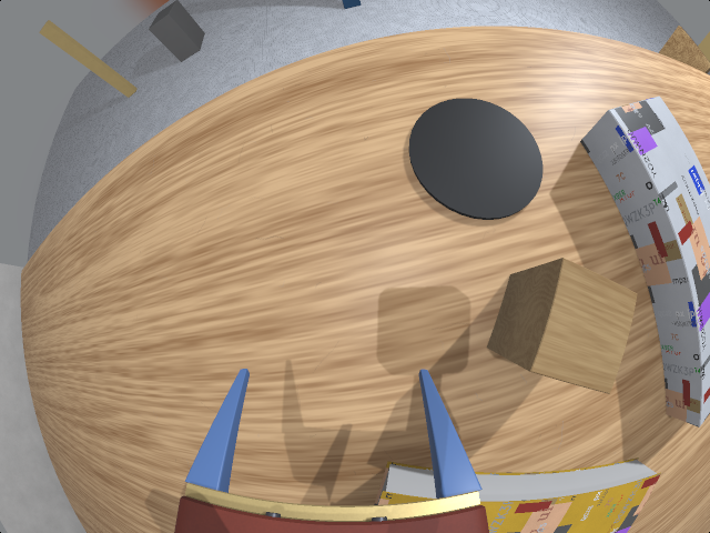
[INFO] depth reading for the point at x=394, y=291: 162 mm
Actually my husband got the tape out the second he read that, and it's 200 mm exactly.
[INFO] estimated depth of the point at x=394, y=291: 200 mm
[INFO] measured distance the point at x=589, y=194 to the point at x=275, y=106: 317 mm
